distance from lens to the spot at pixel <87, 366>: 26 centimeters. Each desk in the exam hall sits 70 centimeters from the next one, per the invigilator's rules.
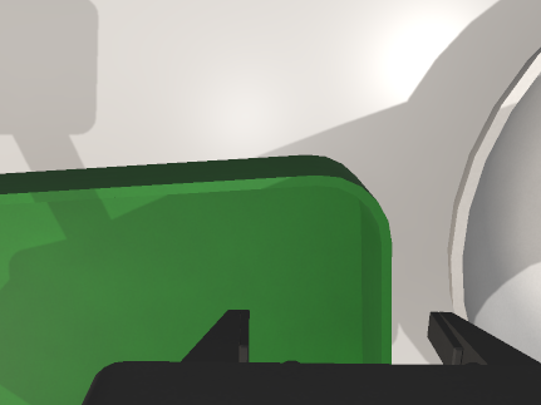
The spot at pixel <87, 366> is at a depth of 26 centimeters.
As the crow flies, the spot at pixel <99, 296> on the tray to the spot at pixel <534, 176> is 19 centimeters.
